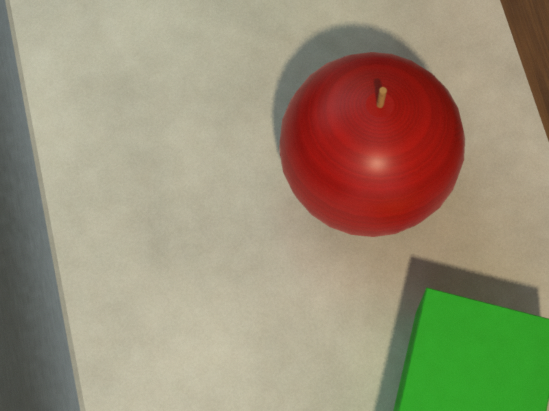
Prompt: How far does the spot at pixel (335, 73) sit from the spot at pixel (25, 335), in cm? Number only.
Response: 103.3

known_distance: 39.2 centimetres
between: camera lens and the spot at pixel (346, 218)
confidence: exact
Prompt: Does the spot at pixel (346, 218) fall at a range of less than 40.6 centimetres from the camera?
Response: yes

